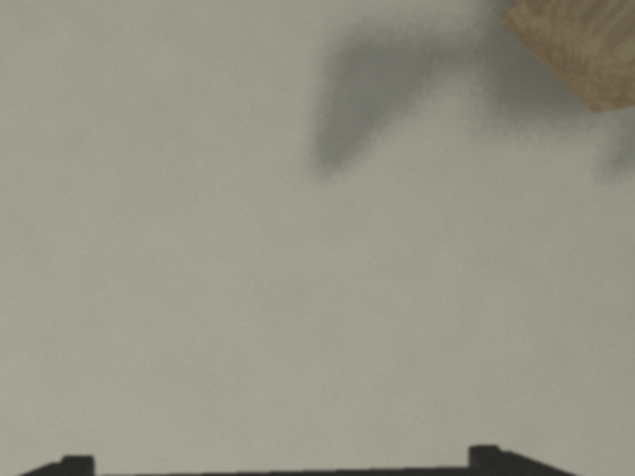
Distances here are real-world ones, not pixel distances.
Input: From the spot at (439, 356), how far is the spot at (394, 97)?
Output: Around 10.3 cm, point to point.
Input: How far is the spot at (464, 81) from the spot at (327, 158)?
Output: Estimated: 6 cm.
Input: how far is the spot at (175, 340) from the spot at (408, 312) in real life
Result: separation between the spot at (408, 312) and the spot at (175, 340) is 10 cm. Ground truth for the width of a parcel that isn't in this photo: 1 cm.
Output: I get 10 cm.
